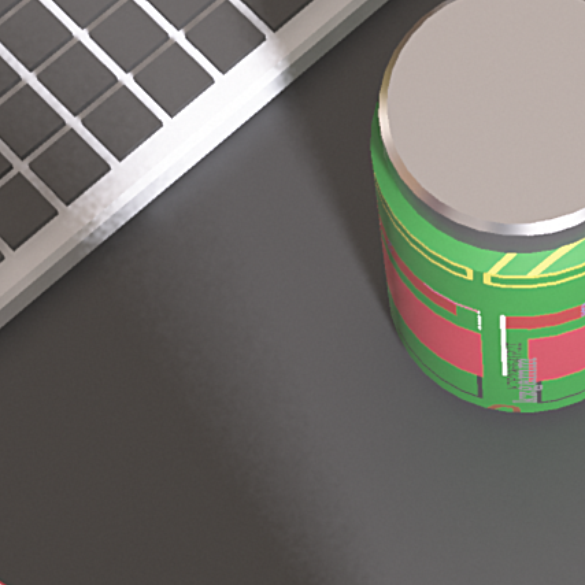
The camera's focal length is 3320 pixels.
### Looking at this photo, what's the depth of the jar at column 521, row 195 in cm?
approx. 78.4 cm

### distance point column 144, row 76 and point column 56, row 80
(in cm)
approx. 2.4 cm

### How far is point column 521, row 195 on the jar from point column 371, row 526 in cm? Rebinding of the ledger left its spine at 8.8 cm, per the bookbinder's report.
approx. 13.3 cm

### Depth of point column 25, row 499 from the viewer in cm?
approx. 89.2 cm

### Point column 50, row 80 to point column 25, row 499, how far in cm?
approx. 11.7 cm

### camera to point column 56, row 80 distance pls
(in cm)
approx. 92 cm

